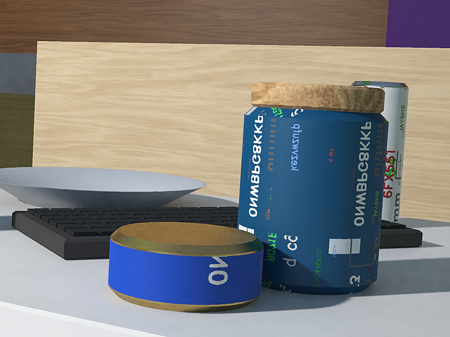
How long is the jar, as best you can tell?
about 121 millimetres

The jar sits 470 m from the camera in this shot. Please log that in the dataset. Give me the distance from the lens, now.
I think there's been a mix-up: it looks like 473 millimetres, not 470 m.

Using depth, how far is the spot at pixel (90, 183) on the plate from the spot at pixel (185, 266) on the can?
about 508 millimetres

